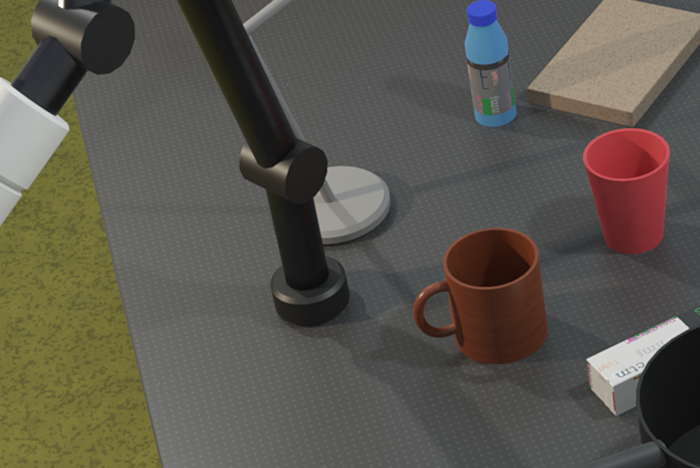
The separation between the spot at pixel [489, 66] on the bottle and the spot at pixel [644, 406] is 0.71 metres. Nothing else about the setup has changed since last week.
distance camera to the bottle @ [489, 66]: 2.97 metres
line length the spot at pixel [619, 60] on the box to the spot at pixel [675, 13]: 0.13 metres
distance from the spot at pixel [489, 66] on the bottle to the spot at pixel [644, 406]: 0.71 metres
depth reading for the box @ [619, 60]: 3.06 metres
